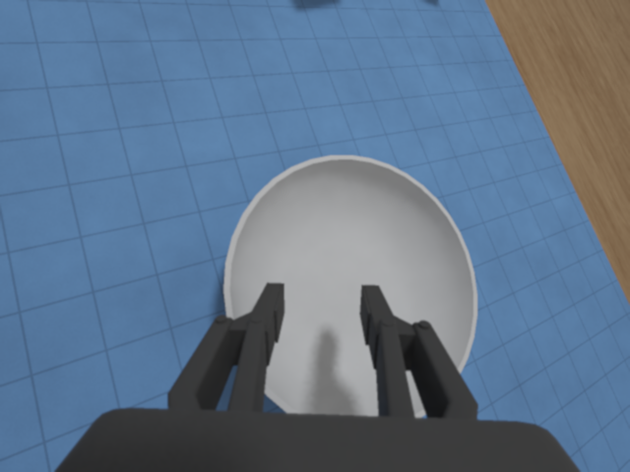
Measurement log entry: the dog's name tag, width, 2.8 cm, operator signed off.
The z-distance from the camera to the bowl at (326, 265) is 21.5 cm.
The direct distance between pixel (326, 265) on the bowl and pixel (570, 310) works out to 24.7 cm.
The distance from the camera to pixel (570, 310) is 28.4 cm.
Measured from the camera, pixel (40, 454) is 14.9 cm away.
